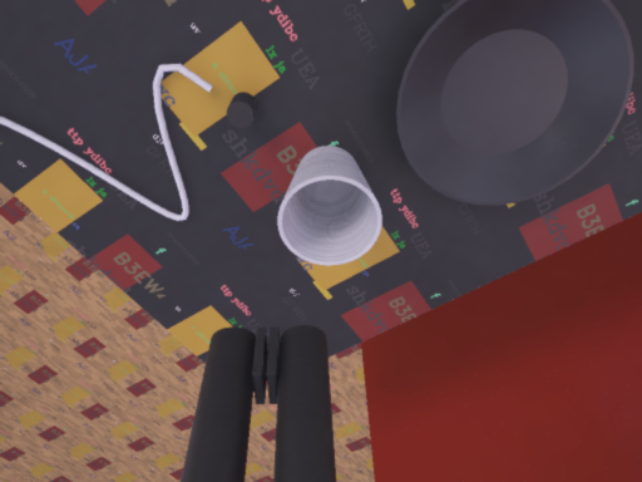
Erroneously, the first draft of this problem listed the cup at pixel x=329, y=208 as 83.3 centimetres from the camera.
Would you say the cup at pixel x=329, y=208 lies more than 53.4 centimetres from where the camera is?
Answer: No
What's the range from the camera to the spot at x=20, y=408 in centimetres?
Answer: About 188.1 centimetres
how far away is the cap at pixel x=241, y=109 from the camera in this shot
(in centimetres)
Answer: About 35.5 centimetres
